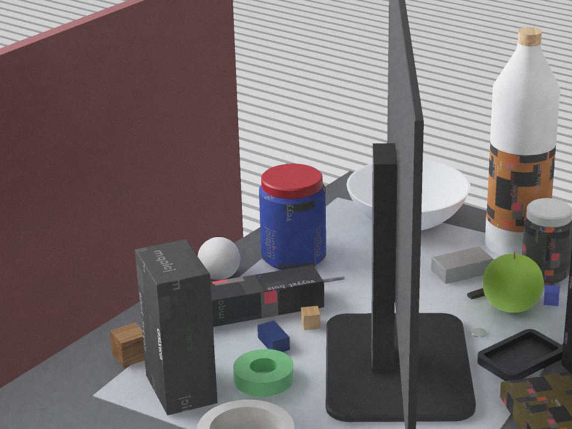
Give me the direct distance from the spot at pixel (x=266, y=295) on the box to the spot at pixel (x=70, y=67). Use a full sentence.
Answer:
The segment joining the spot at pixel (x=266, y=295) on the box and the spot at pixel (x=70, y=67) has a length of 44.9 cm.
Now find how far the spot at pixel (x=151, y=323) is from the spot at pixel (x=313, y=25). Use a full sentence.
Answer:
Taking depth into account, the spot at pixel (x=313, y=25) and the spot at pixel (x=151, y=323) are 362 cm apart.
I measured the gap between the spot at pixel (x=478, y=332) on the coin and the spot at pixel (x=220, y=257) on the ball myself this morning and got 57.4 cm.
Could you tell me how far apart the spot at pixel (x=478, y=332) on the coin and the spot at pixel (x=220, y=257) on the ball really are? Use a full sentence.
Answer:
The Euclidean distance from the spot at pixel (x=478, y=332) on the coin to the spot at pixel (x=220, y=257) on the ball measures 57.4 cm.
